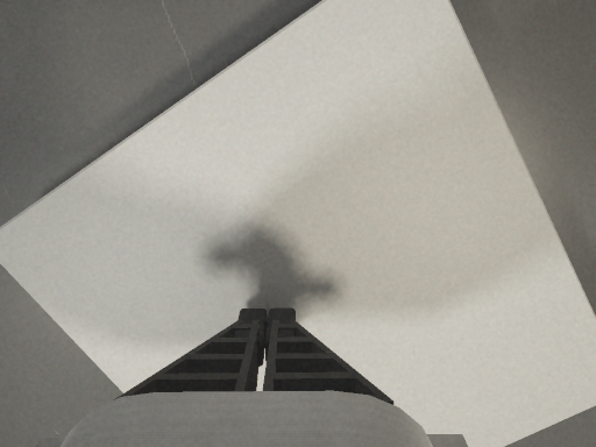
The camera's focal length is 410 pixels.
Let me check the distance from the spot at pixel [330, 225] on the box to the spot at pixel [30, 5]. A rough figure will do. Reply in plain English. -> I'd say 12 cm.
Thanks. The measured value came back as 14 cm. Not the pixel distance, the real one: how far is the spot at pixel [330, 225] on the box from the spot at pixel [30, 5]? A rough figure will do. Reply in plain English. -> That's given as 14 cm.
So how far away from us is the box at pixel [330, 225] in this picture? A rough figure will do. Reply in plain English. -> Depth: 15 cm.
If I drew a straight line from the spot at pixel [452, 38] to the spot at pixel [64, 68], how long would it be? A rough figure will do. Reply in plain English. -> I get 14 cm.
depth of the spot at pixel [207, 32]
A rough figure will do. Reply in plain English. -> 16 cm from the camera.
